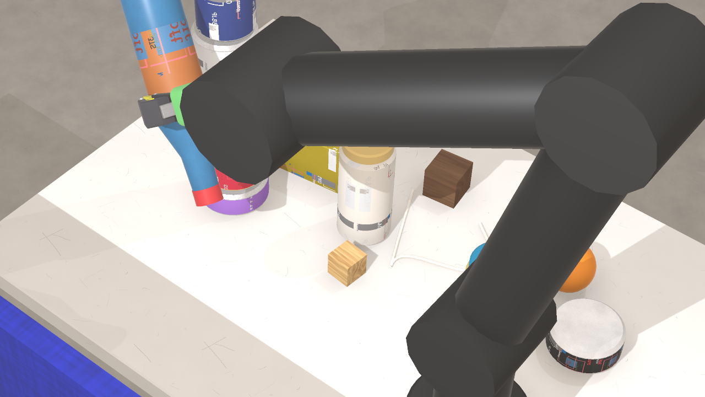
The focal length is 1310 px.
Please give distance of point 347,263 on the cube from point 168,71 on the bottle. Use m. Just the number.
0.32
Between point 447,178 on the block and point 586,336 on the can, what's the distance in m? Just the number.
0.27
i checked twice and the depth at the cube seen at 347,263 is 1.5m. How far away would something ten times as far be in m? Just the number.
15
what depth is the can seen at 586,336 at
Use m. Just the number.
1.43
